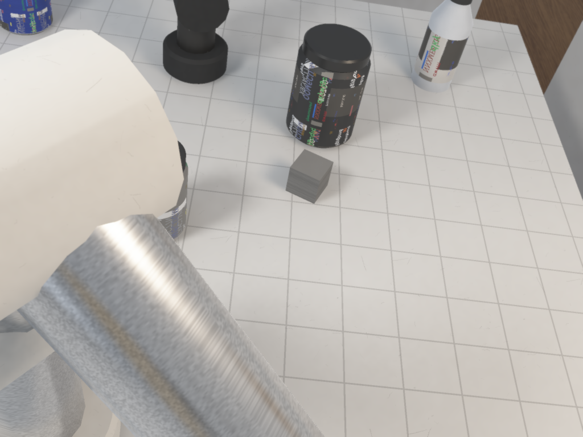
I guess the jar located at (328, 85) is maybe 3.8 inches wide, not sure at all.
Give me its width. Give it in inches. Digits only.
3
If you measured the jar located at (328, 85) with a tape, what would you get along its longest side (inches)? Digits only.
5.4
